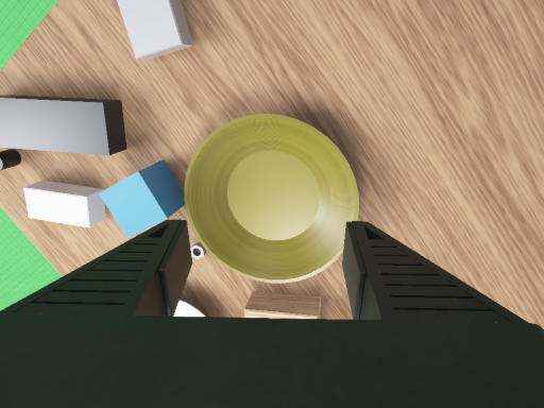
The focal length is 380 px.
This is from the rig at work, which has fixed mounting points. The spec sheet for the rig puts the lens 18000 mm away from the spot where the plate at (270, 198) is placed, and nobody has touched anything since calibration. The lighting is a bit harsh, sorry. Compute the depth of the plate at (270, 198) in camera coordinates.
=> That 18000 mm doesn't fit this picture. I'd estimate 319 mm.
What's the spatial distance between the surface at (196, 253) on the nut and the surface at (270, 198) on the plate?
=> 93 mm
